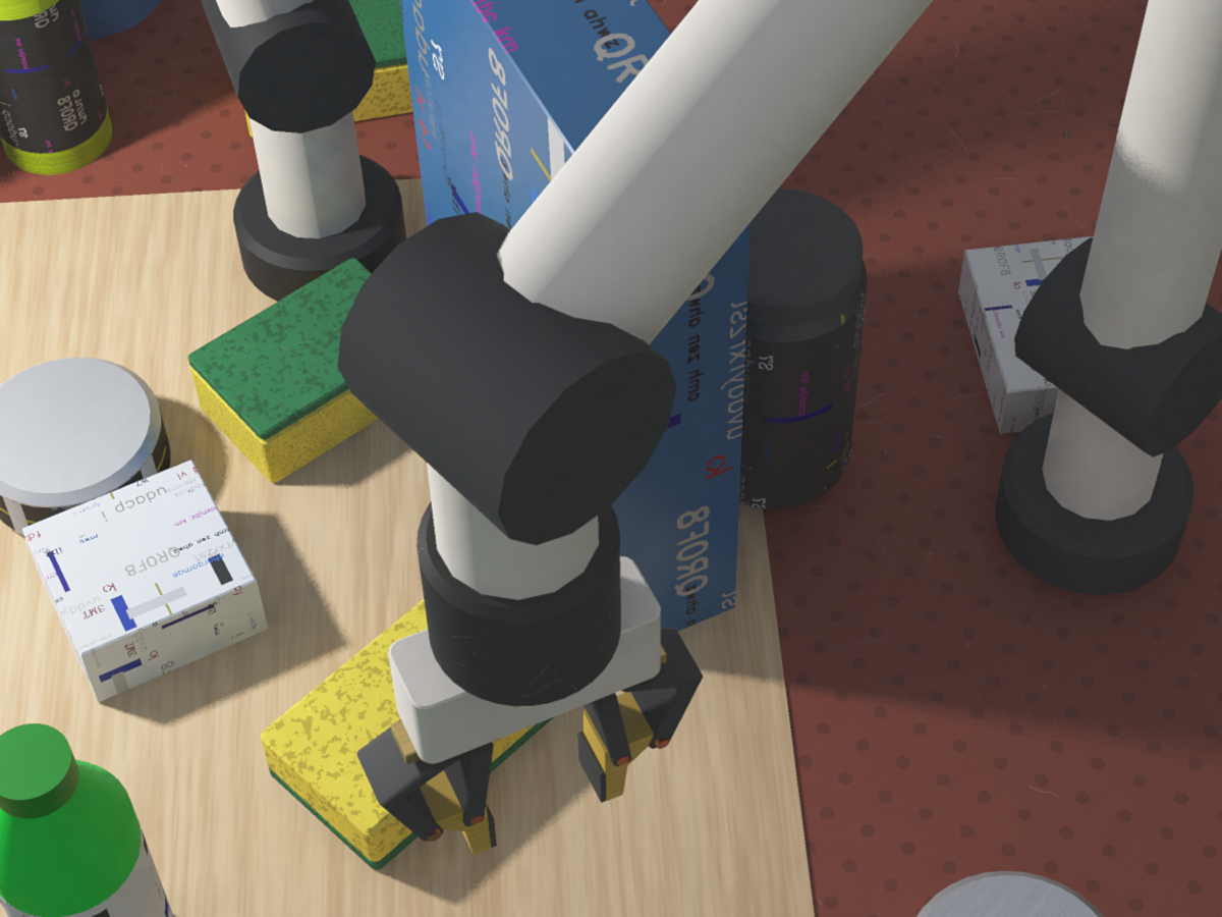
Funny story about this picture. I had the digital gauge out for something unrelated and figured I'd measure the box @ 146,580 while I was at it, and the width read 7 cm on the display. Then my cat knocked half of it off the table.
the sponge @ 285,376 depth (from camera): 92 cm
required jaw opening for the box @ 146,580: 7 cm
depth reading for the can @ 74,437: 90 cm
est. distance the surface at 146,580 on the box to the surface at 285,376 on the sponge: 11 cm
